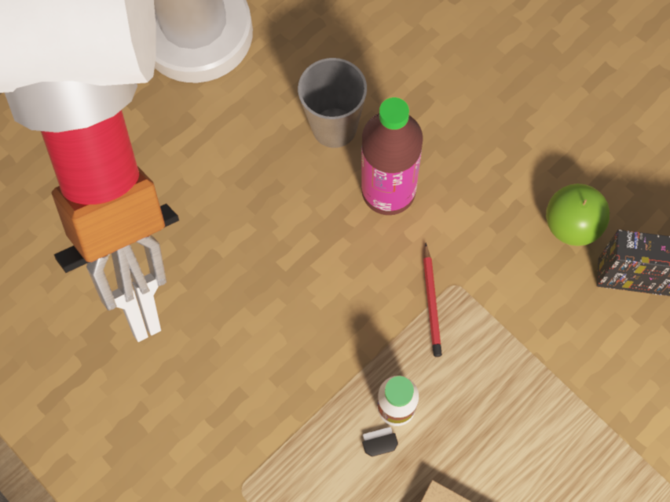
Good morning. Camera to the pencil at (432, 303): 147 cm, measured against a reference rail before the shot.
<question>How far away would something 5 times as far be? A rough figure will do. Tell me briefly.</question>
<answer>It works out to 735 cm.</answer>
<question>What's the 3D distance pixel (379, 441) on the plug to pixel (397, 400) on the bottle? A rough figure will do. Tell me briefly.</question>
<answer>11 cm</answer>
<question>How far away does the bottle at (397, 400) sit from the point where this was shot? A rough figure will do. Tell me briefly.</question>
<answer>The depth is 132 cm.</answer>
